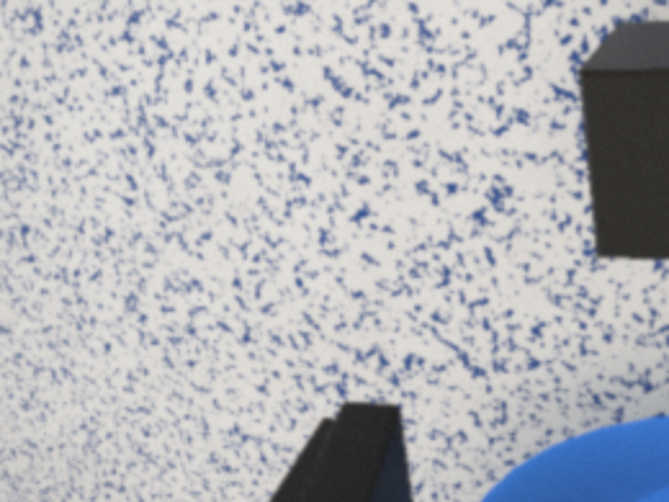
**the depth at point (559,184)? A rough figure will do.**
23 cm

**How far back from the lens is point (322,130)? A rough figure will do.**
26 cm

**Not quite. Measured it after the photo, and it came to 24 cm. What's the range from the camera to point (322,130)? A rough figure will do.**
24 cm

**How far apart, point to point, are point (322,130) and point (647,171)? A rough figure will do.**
10 cm

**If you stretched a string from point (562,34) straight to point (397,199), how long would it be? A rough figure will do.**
6 cm

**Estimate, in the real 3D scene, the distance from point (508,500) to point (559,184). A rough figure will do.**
9 cm

